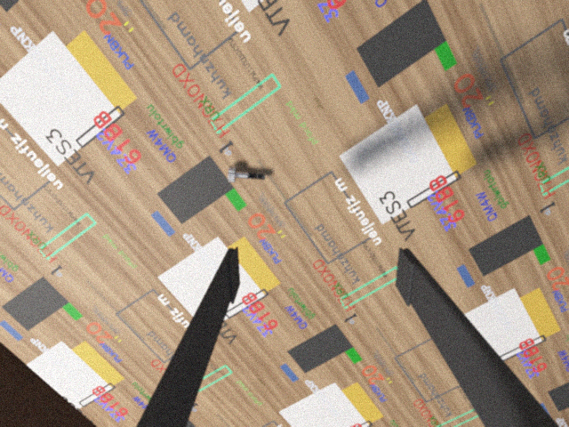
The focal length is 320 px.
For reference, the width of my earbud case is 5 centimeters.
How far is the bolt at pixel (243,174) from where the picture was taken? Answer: Approx. 22.7 centimeters
